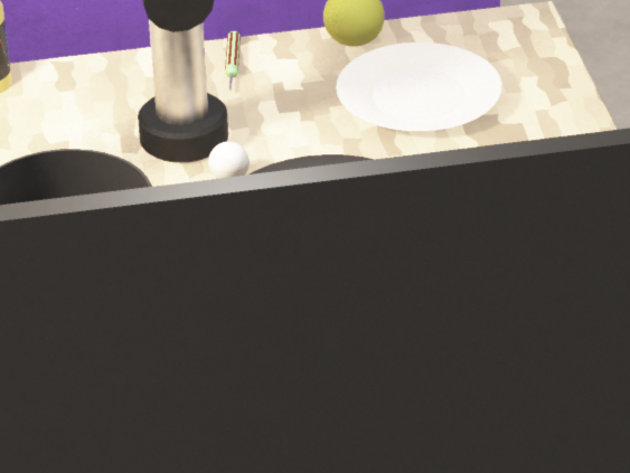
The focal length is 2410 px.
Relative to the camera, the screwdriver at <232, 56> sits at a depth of 252 cm.
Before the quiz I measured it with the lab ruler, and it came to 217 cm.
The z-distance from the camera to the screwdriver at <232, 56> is 217 cm.
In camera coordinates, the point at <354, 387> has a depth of 162 cm.
